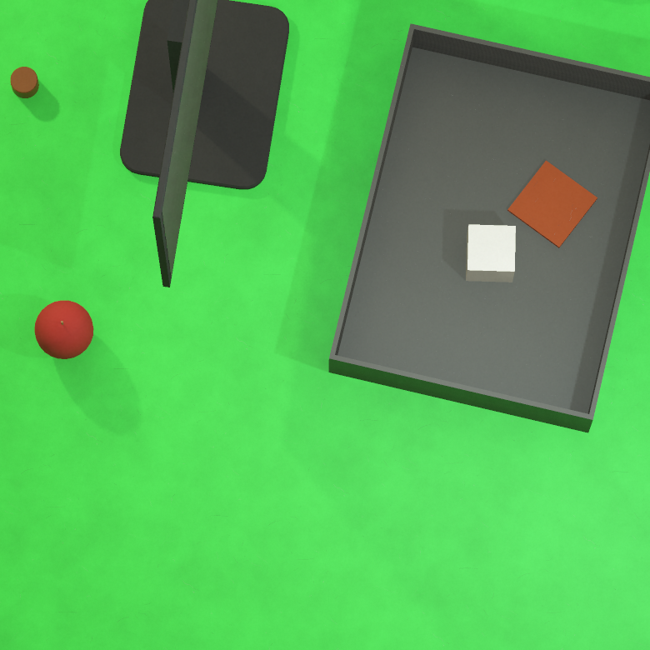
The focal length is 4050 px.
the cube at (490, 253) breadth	0.05 m
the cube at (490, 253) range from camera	4.55 m
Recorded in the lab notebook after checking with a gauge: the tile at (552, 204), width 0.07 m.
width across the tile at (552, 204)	0.07 m
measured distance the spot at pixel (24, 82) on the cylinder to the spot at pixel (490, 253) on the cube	0.56 m
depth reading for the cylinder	4.53 m
